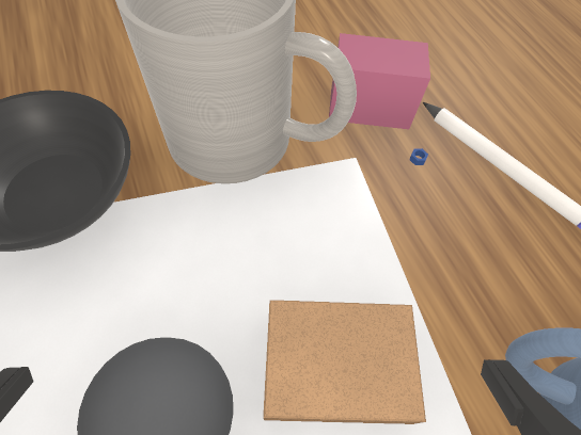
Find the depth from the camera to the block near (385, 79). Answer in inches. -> 9 in
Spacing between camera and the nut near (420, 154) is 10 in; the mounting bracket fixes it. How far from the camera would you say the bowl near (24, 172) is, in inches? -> 9 in
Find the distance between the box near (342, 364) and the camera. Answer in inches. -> 7 in
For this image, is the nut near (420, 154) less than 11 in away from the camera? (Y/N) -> Y
